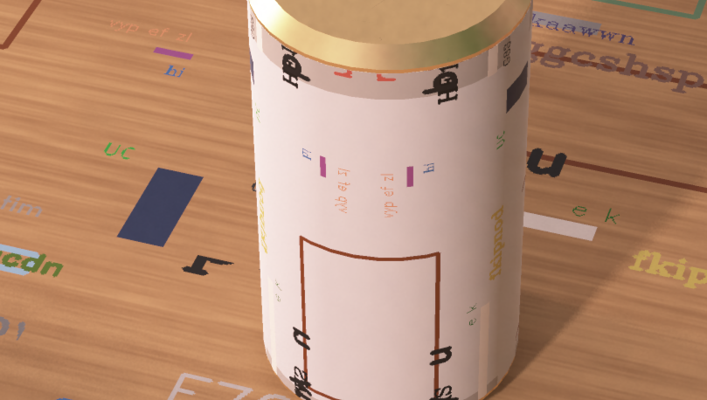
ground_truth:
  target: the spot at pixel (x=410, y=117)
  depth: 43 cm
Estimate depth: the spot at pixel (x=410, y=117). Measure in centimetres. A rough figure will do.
43
